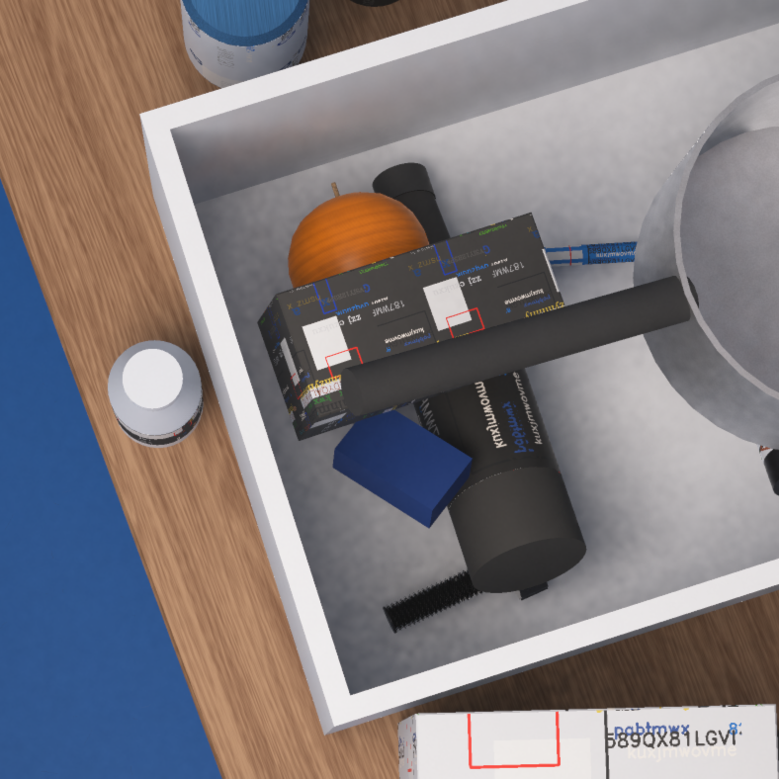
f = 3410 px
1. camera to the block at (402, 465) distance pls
1.68 m
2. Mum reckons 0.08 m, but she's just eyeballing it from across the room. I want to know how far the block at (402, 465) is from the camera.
1.68 m
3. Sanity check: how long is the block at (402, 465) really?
0.06 m
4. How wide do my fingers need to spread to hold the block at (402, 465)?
0.04 m
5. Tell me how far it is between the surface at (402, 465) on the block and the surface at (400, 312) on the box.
0.09 m
